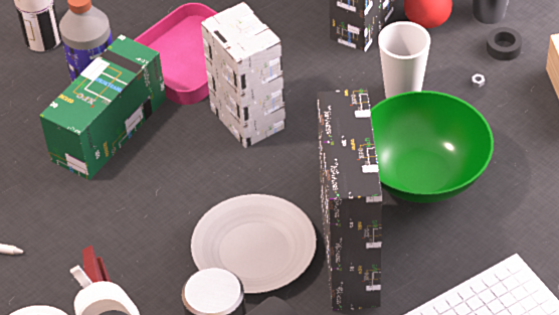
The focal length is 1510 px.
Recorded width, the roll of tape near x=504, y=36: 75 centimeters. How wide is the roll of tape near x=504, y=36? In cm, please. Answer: 75 centimeters can't be right. It looks like about 5 centimeters.
